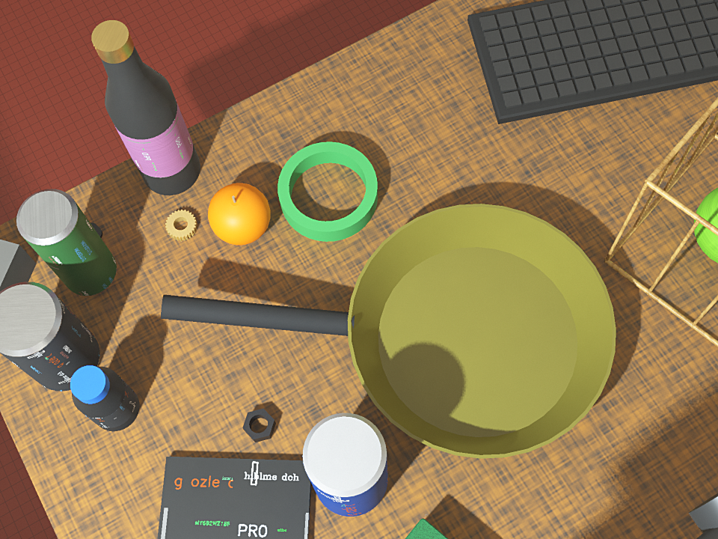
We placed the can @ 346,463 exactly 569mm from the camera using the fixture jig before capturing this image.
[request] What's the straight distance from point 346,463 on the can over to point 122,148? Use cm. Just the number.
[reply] 101
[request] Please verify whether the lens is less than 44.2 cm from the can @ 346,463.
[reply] no
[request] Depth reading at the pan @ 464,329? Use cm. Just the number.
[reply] 68.8
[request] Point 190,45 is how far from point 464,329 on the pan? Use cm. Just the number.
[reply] 99.2
